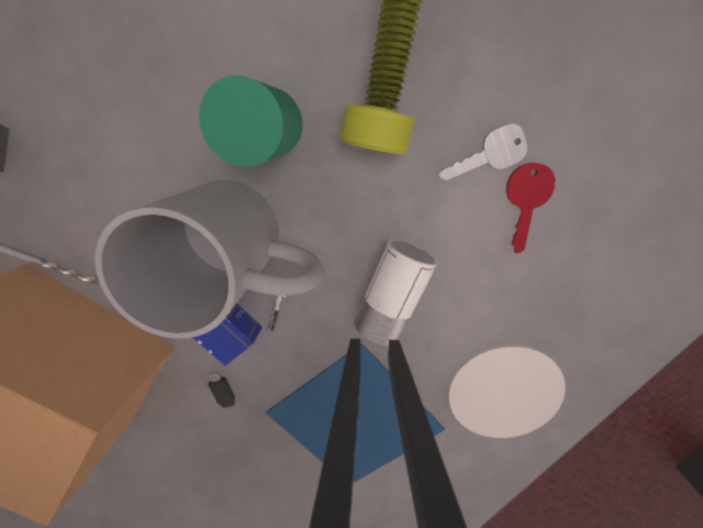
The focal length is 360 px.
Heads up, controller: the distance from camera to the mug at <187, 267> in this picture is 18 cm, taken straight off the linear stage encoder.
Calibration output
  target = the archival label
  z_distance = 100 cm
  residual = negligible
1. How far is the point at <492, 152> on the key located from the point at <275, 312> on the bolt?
about 13.7 cm
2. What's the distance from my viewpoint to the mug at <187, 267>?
18 cm
